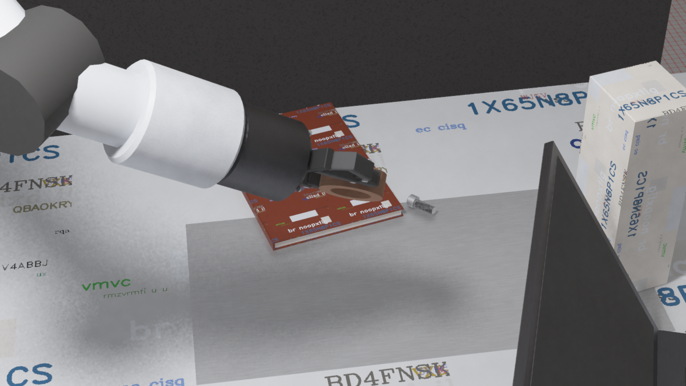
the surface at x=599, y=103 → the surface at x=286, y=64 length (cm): 62.8
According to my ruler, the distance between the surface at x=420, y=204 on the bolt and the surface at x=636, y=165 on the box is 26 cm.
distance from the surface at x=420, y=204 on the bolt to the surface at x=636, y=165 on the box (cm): 26
